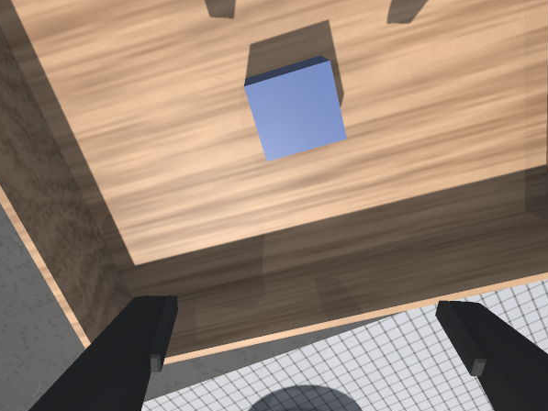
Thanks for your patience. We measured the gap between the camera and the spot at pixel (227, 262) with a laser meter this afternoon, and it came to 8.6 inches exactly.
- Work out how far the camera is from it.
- 8.6 inches
